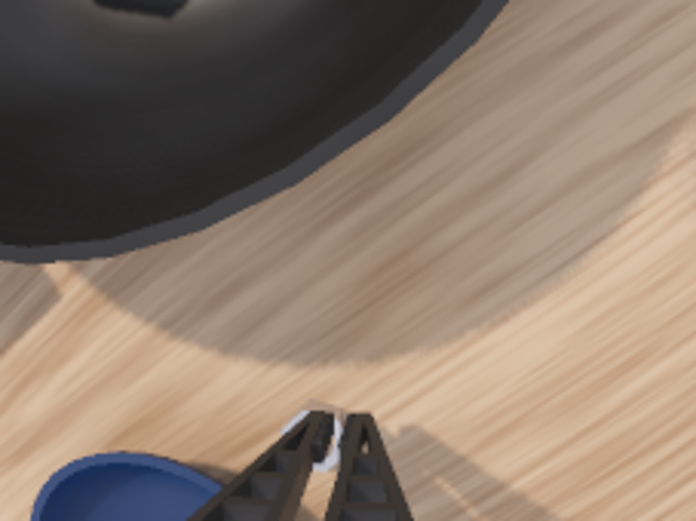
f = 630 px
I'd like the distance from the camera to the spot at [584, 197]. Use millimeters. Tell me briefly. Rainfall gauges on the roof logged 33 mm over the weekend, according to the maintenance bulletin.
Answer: 148 mm from the camera.
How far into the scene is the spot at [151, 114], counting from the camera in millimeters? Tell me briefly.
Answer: Depth: 141 mm.
